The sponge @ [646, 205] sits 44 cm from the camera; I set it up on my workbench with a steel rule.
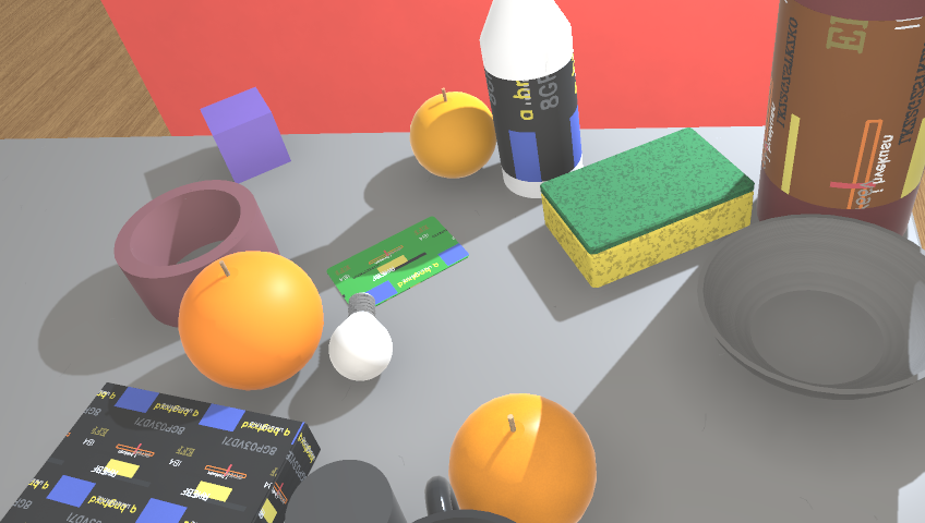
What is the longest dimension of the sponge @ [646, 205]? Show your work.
Depth = 44.0 cm, as given
Edge pixels: (558, 240), (736, 167)
Size in the image = sqrt((736 - 558)**2 + (240 - 167)**2) = 192 px
Focal length ~ 780 px
True size = depth * size in the image / focal length = 44.0 * 192 / 780 = 10.8 cm
